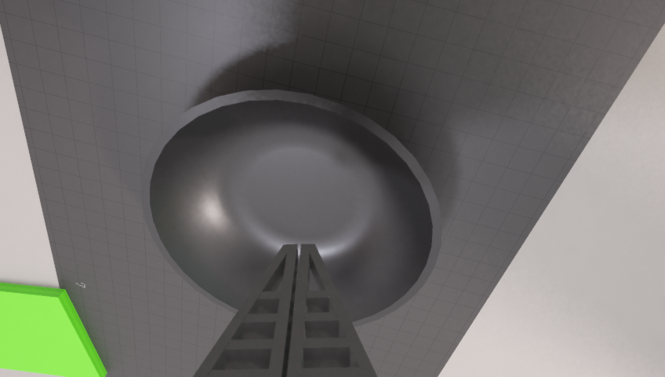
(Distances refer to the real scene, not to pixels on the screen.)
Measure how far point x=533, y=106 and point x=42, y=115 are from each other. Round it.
18 cm

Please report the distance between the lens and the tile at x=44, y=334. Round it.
24 cm

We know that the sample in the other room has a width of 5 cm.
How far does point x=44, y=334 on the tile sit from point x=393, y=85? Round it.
24 cm

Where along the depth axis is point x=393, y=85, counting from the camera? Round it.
14 cm

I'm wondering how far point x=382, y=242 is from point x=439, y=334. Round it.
7 cm

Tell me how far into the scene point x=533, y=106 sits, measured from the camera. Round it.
14 cm

